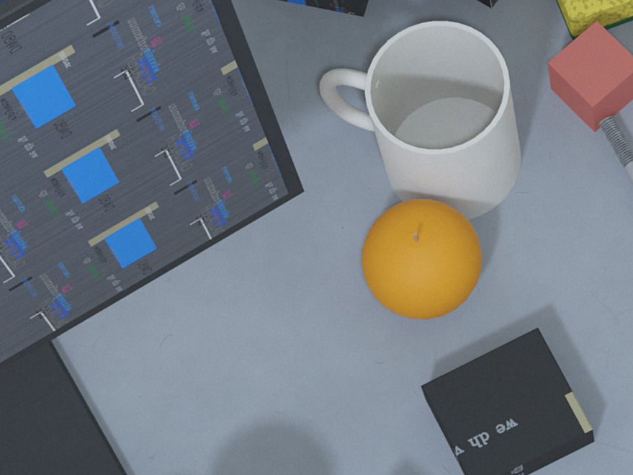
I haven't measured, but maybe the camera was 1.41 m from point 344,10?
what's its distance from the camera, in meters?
1.62 m
